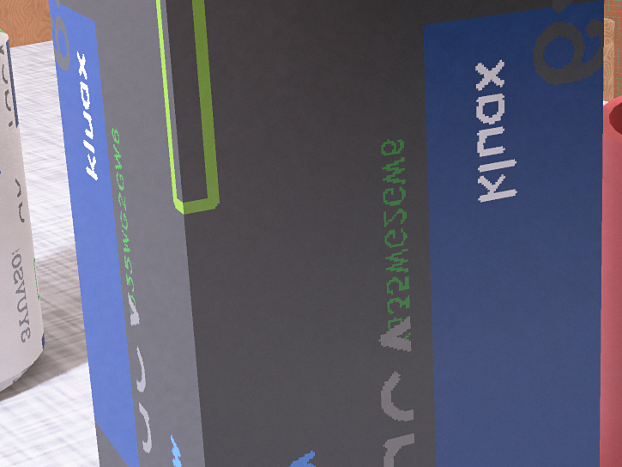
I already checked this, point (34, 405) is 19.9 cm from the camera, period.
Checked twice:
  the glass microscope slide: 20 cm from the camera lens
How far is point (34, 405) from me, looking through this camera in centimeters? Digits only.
19.9
